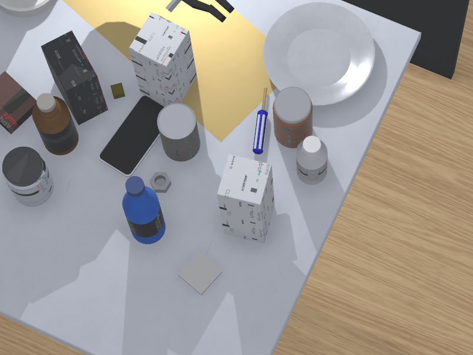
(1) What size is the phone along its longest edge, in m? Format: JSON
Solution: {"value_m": 0.14}
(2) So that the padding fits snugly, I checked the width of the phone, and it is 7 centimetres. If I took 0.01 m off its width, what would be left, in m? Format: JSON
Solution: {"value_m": 0.06}
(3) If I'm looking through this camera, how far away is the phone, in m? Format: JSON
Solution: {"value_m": 2.88}
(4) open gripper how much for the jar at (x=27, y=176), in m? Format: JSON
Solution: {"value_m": 0.07}
